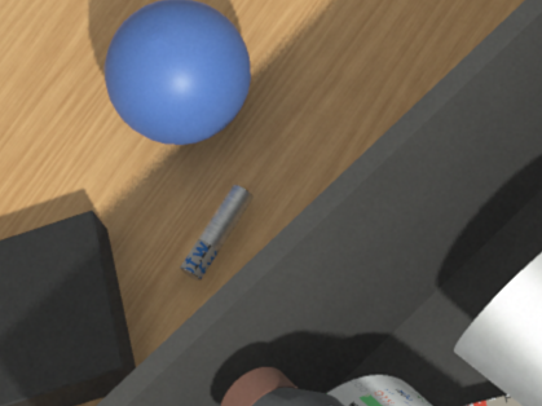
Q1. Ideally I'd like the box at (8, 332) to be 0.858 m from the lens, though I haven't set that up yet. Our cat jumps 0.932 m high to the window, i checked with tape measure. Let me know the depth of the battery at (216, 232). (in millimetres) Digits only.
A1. 999

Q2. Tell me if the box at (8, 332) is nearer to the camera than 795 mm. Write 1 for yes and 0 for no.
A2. 0

